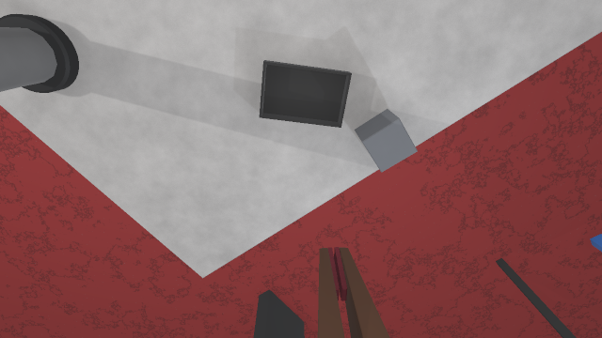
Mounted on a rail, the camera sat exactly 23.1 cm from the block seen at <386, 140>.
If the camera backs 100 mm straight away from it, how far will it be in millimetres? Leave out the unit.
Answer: 331
